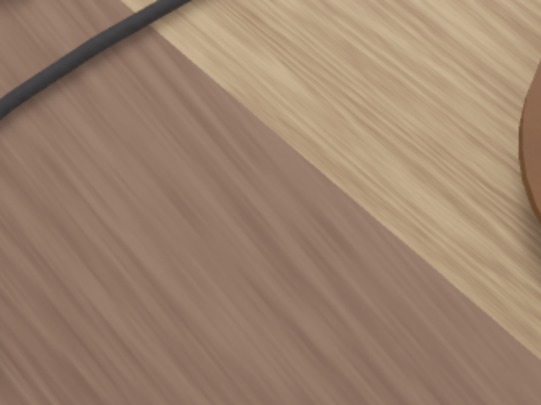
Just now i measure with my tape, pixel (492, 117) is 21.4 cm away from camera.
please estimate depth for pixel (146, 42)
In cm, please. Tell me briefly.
That's 23.8 cm.

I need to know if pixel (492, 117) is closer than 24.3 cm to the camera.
yep

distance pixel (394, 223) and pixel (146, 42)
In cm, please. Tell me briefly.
8.7 cm

